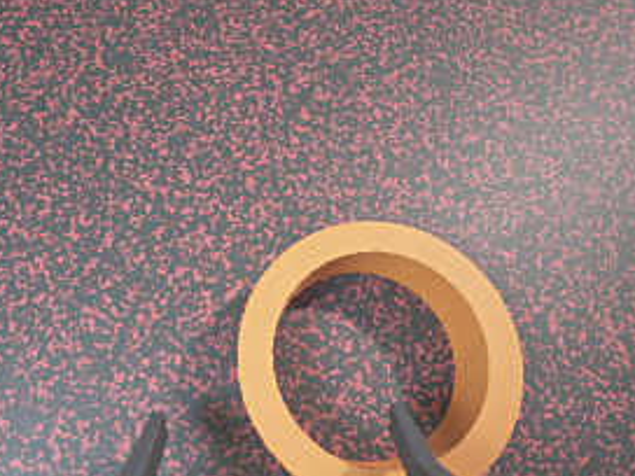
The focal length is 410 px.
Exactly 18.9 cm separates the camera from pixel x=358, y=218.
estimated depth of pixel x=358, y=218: 18.9 cm
